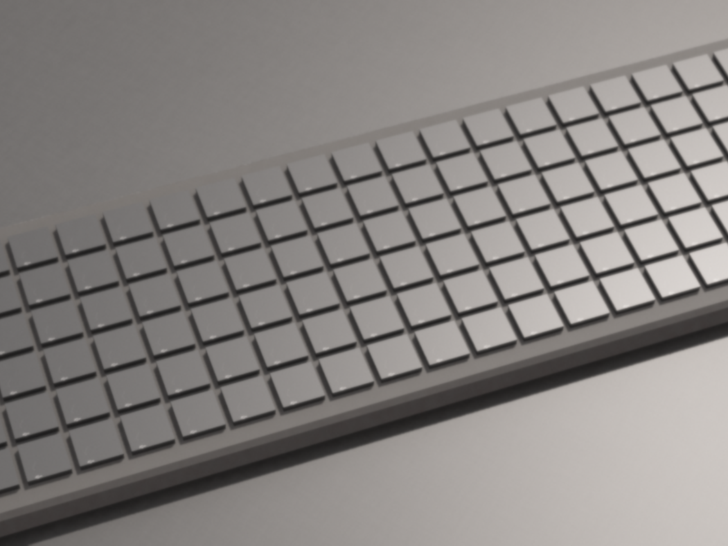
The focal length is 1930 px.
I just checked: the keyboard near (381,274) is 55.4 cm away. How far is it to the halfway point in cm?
27.7 cm
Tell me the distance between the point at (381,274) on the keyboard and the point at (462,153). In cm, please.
5.2 cm
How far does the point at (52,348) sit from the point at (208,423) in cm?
5.1 cm
